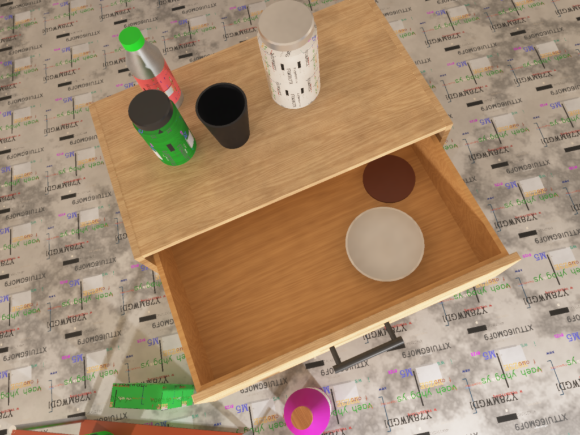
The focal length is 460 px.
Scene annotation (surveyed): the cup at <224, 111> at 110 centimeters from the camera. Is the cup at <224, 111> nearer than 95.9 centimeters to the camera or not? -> No.
